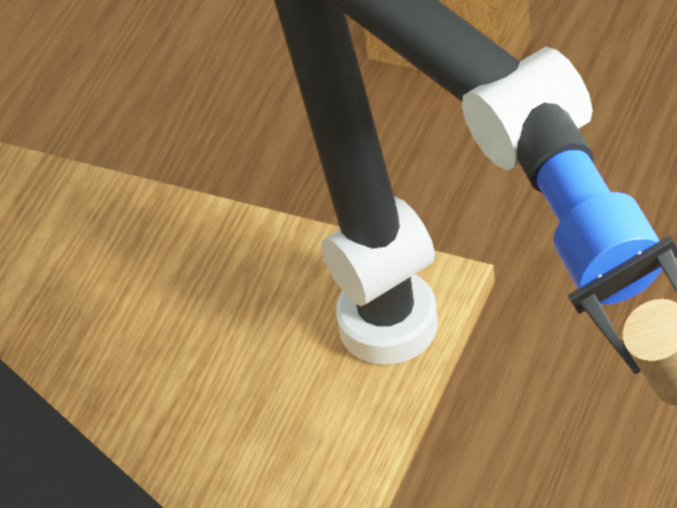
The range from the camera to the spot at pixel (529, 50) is 351 cm.
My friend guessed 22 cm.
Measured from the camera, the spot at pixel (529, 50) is 351 cm away.
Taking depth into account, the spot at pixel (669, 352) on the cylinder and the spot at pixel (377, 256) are 49 cm apart.
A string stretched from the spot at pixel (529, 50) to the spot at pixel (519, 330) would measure 50 cm.
